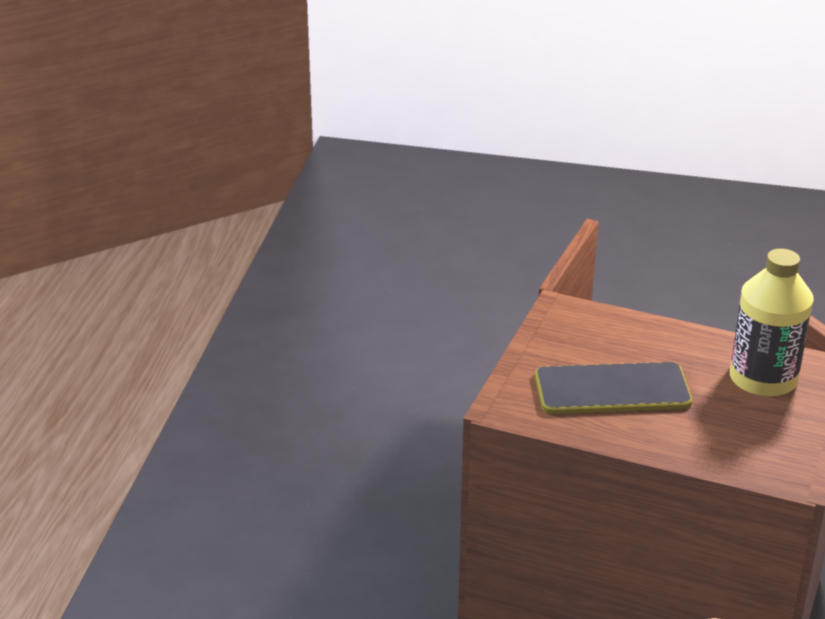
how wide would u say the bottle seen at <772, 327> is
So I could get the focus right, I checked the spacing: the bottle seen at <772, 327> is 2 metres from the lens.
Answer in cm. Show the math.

Distance from the camera = 200.0 cm, as given
Edge pixels: (738, 316), (807, 327)
Span in the image = sqrt((807 - 738)**2 + (327 - 316)**2) = 70 px
Focal length ~ 1570 px
Real span = distance from the camera * span in the image / focal length = 200.0 * 70 / 1570 = 8.9 cm
